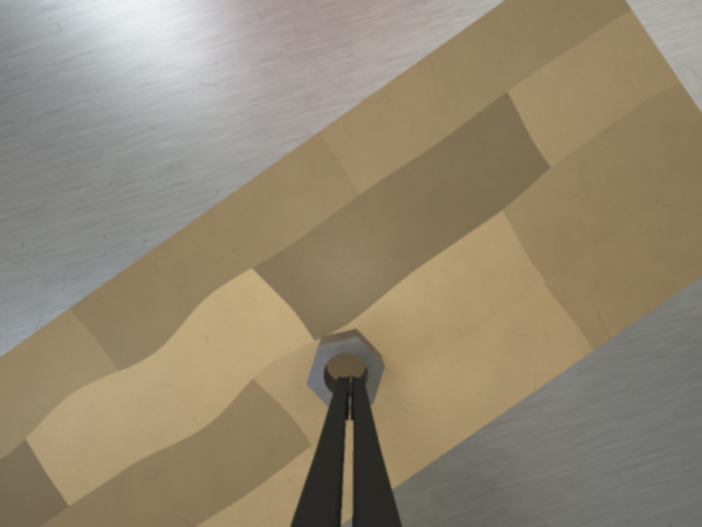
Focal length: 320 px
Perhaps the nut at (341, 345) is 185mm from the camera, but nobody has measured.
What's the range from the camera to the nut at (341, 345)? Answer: roughly 174mm
